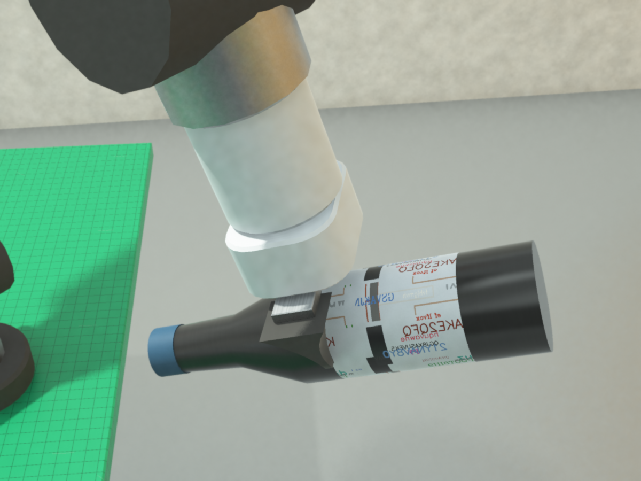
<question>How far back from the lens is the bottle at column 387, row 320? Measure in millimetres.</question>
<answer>465</answer>
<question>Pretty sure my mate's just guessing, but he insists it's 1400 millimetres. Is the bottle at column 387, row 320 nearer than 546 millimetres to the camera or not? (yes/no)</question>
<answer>yes</answer>
